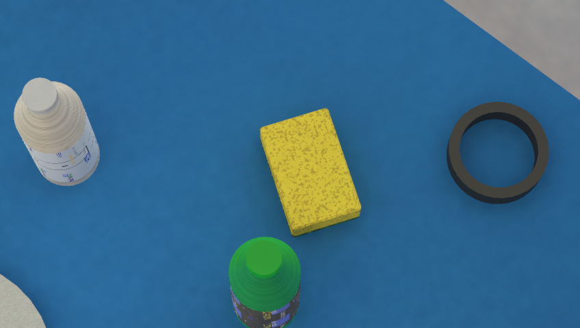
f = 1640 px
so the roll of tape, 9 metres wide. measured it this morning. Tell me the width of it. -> About 0.1 metres, going by the photo. Is 9 metres a typo?
